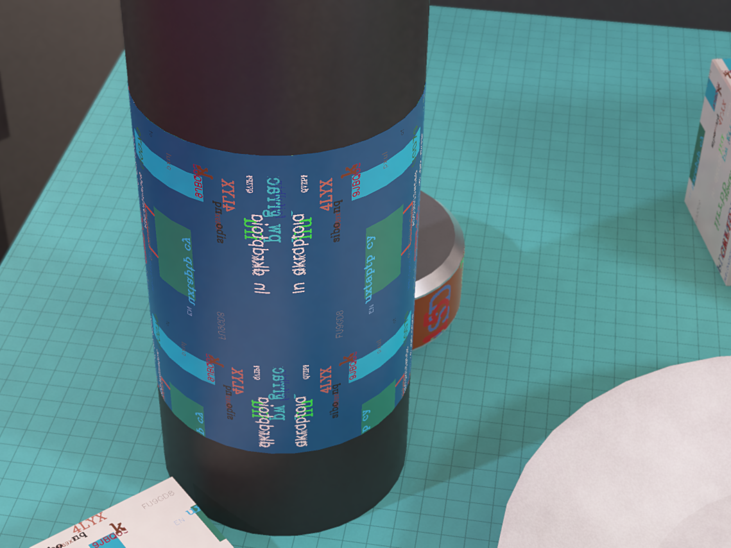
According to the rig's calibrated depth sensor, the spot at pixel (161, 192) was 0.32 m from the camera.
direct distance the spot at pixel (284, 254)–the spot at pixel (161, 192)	0.03 m.
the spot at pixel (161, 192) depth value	0.32 m.
